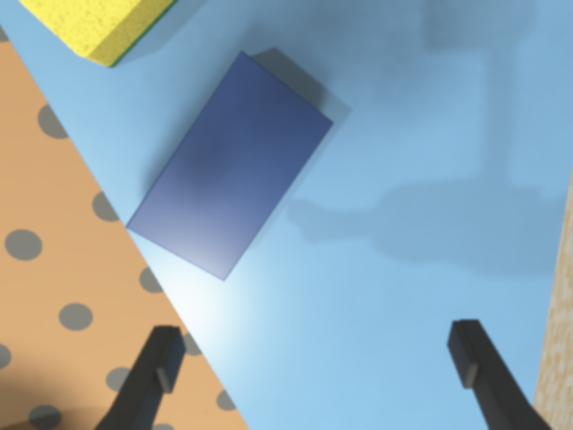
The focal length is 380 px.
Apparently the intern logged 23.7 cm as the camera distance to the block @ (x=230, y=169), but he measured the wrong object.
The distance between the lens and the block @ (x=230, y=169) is 17.1 cm.
